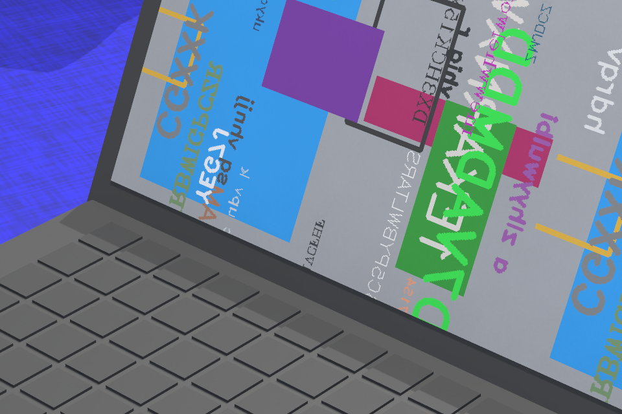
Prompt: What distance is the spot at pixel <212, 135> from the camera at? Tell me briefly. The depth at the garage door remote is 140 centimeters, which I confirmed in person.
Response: Depth: 74.4 centimeters.

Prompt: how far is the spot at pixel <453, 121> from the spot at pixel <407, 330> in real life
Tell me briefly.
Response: Just about 6.9 centimeters.

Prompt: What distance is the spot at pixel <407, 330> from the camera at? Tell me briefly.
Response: Roughly 68.9 centimeters from the viewpoint.

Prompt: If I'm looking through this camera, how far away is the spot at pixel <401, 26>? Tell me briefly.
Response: 69.7 centimeters or so.

